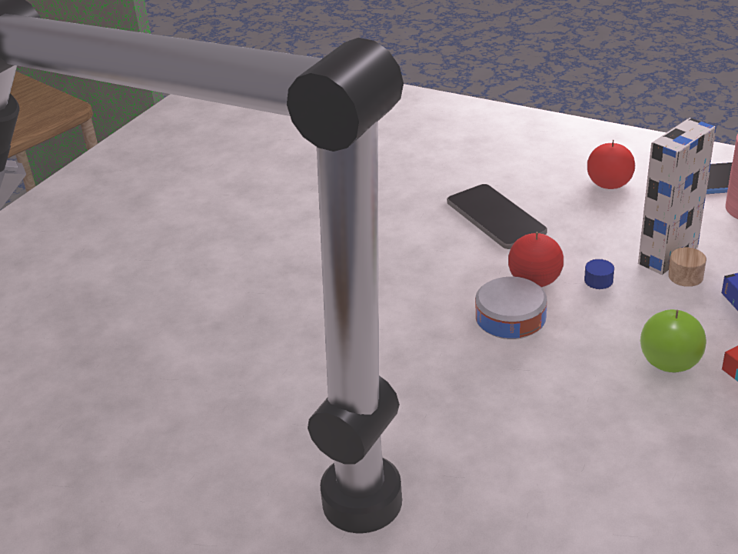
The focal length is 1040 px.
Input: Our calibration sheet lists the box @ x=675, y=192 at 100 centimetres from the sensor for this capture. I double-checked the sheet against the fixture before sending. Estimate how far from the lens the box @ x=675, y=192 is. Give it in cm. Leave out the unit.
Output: 100
